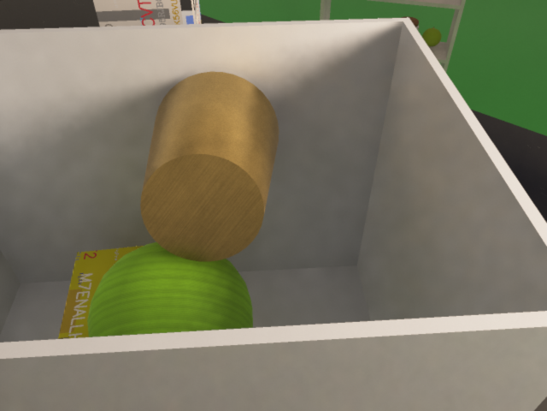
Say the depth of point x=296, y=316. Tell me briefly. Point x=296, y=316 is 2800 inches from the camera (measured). I think there's been a mix-up: it looks like 14.9 inches, not 2800 inches.
